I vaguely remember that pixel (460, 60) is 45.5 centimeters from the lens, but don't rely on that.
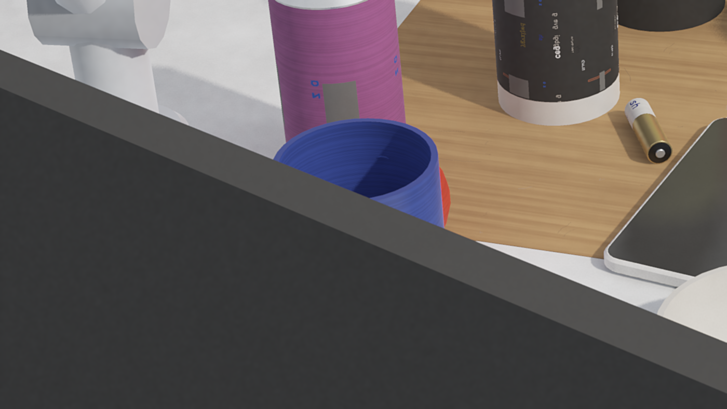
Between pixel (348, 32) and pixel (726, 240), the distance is 21.8 centimeters.
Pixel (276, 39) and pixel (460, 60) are 19 centimeters apart.
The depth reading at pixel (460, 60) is 125.4 centimeters.
